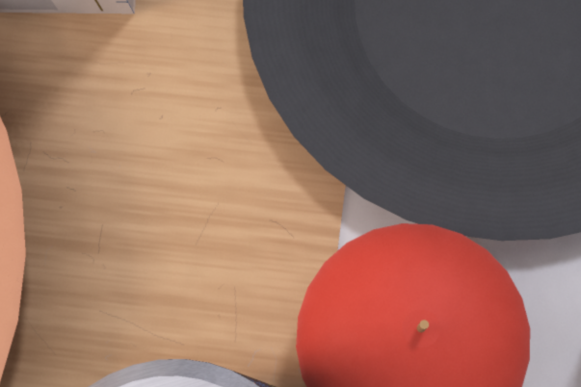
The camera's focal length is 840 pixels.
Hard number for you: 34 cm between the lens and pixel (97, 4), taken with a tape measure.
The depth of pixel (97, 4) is 34 cm.
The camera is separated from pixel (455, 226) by 30 cm.
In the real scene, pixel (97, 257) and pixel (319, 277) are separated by 10 cm, point to point.
